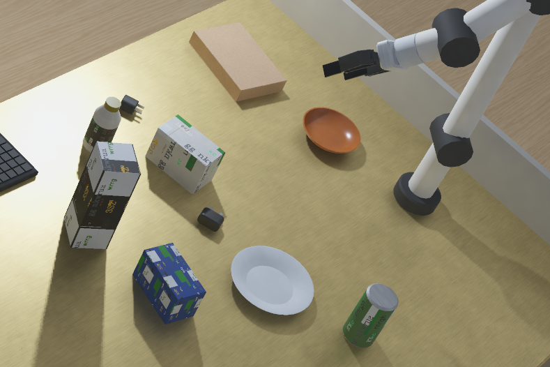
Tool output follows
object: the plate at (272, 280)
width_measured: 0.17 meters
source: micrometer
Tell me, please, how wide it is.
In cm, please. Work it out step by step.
Physical span ≈ 17.0 cm (your figure)
There's nothing to calculate: the width is 17.0 cm.
